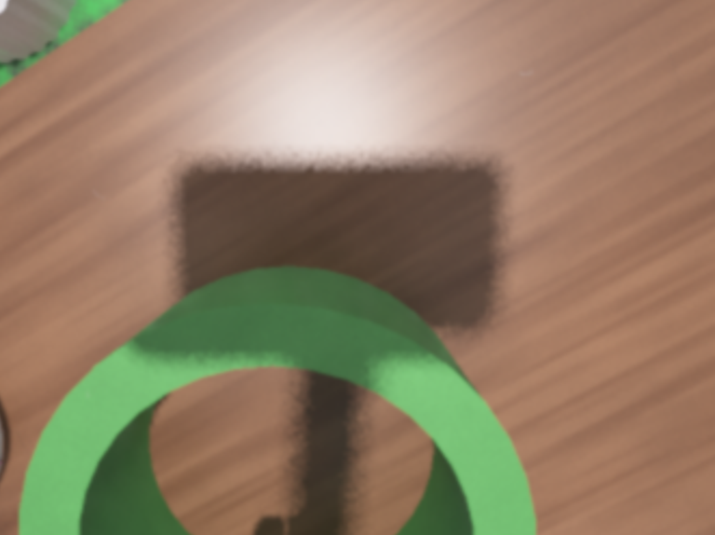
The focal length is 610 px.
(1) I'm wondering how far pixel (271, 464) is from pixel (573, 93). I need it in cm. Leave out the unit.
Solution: 11.9
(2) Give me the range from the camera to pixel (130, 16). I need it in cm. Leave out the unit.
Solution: 14.3
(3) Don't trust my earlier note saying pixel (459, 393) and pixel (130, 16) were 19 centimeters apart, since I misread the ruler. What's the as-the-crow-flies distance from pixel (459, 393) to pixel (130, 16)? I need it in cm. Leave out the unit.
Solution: 11.3
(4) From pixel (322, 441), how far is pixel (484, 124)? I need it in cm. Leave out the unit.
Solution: 9
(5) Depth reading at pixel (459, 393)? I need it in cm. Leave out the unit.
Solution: 10.9
